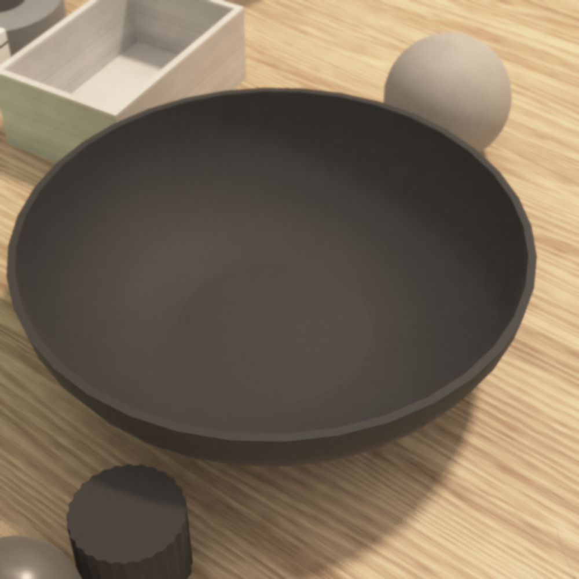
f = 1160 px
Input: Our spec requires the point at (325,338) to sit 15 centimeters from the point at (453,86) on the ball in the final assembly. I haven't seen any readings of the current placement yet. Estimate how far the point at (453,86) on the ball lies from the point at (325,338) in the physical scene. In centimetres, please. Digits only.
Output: 12.6
